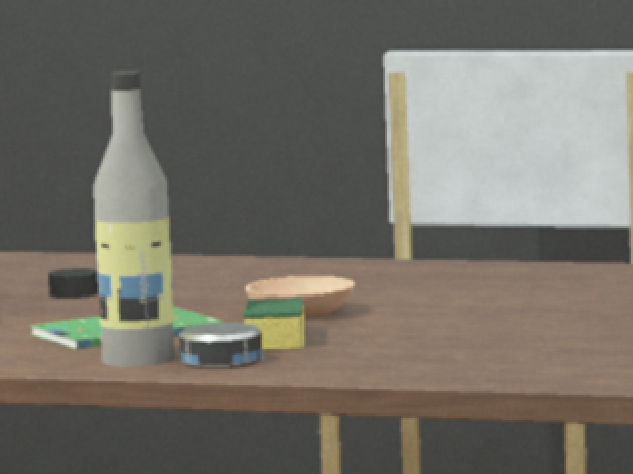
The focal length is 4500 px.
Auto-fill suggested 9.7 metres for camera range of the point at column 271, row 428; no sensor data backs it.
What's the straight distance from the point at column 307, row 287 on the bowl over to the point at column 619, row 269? About 0.39 metres apart.
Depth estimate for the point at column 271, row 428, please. About 7.88 metres from the camera.
